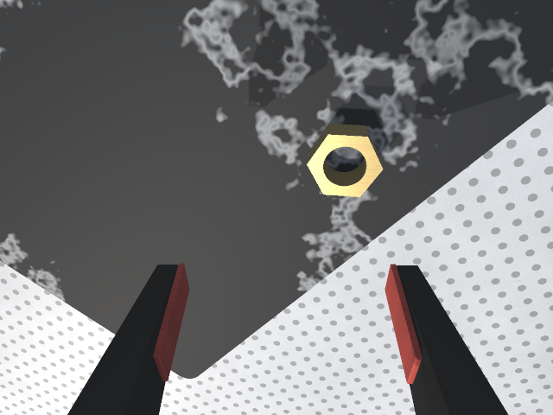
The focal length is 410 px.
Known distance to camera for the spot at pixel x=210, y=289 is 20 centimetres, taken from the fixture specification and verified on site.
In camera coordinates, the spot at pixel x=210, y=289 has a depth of 20 centimetres.
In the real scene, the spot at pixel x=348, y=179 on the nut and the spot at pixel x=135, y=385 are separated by 10.5 centimetres, point to point.
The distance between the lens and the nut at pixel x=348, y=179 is 15.5 centimetres.
